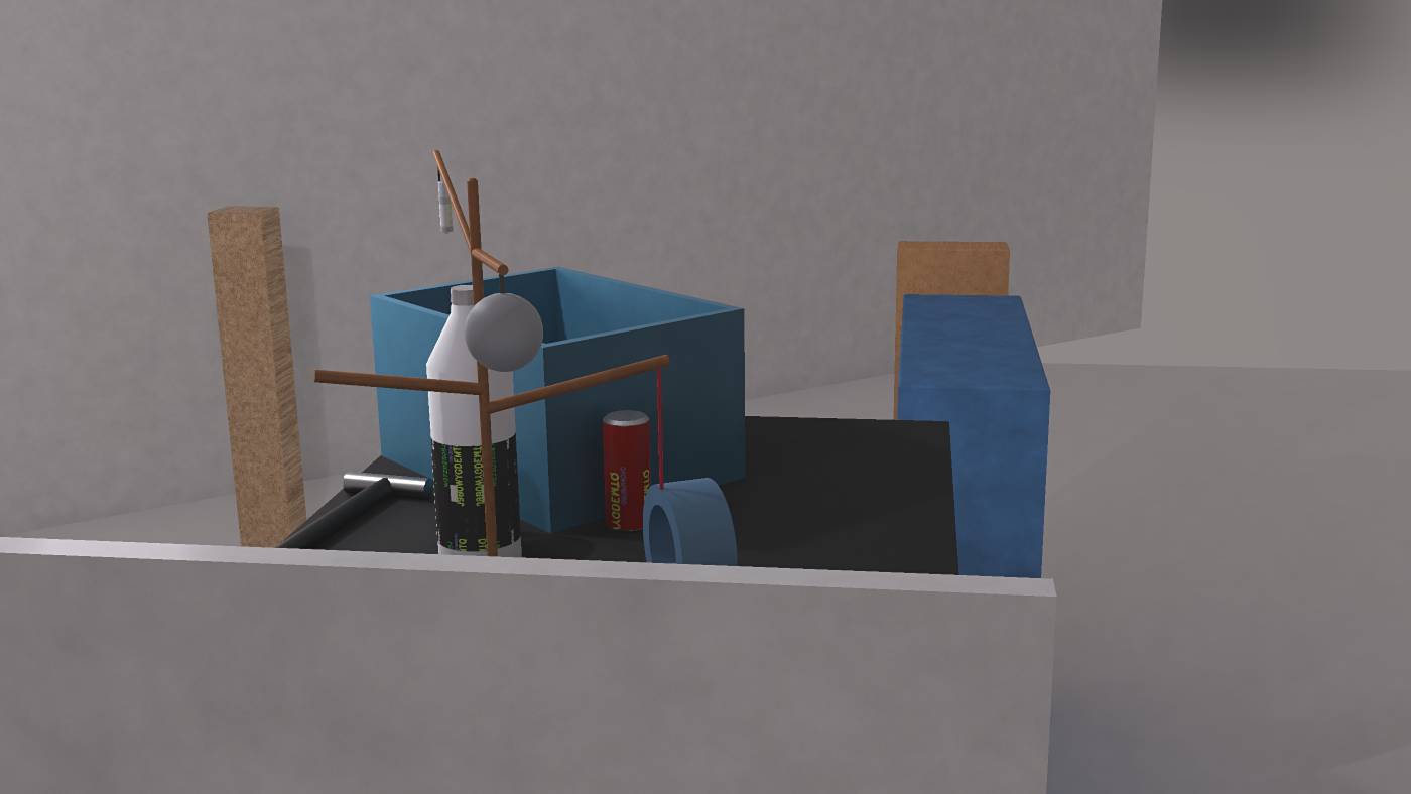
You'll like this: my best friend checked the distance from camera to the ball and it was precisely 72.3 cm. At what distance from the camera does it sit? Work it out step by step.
Distance ≈ 72.3 cm (your figure)
No estimate is needed, so the answer is 72.3 cm.
